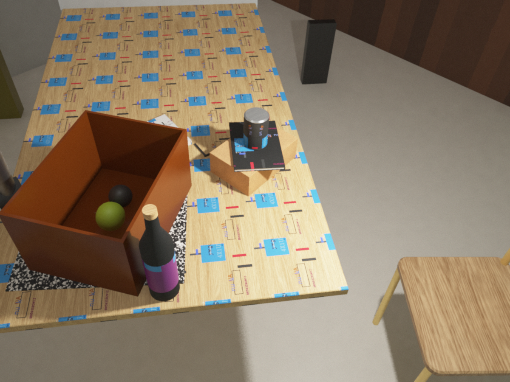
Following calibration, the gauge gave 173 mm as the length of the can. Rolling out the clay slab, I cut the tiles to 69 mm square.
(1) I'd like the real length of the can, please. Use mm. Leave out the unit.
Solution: 173
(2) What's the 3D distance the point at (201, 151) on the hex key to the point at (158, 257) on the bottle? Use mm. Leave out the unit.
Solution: 806
